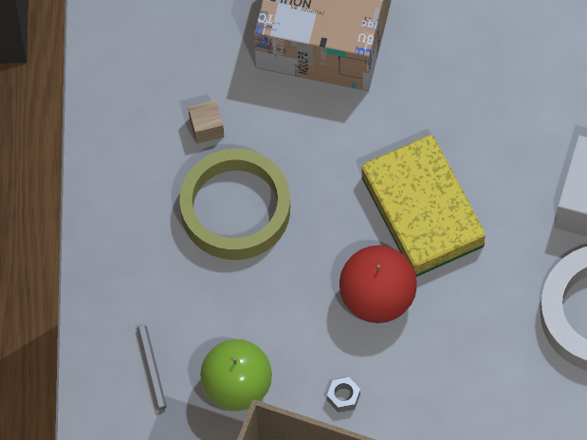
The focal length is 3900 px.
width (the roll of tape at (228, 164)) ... 0.1 m.
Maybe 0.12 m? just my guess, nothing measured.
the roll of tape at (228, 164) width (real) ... 0.1 m.
